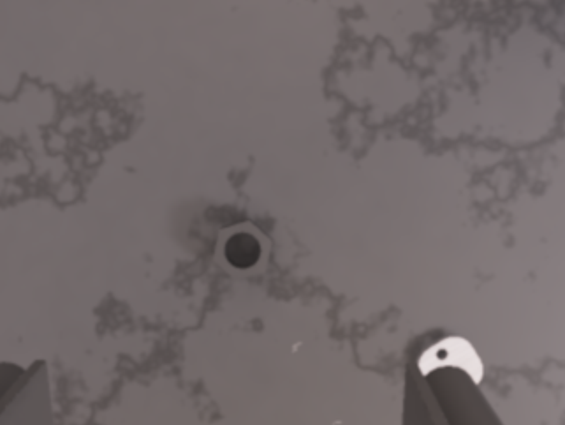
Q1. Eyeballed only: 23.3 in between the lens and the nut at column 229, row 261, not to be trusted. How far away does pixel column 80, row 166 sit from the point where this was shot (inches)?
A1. 6.6 in

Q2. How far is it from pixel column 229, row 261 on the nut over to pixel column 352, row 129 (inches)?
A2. 2.2 in

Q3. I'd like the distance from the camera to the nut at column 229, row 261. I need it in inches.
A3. 6.5 in

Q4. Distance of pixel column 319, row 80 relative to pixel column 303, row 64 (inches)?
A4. 0.3 in

